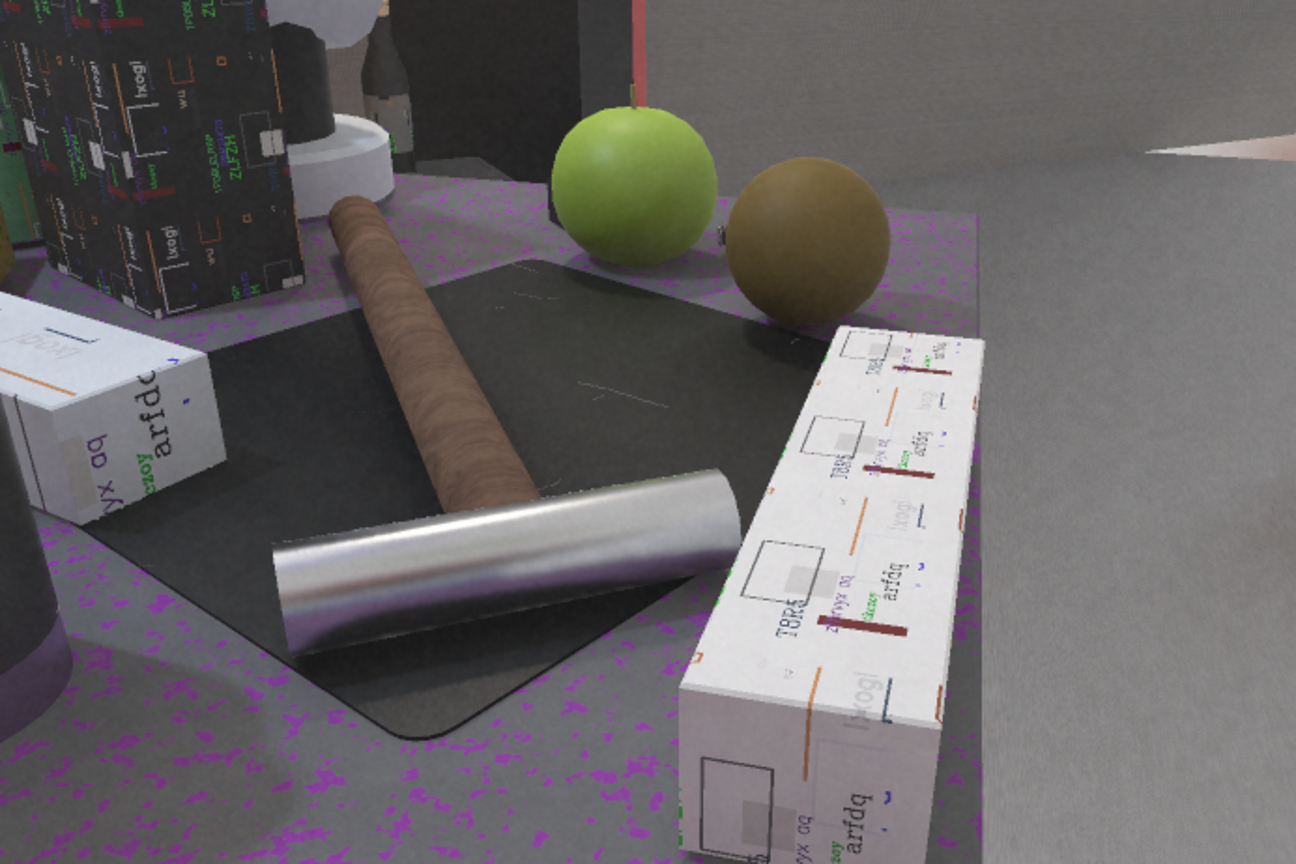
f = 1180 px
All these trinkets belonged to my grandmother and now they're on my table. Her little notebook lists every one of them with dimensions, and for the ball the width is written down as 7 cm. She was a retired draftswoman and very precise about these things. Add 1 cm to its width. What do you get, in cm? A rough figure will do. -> 8 cm
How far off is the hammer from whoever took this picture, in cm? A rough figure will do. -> 33 cm
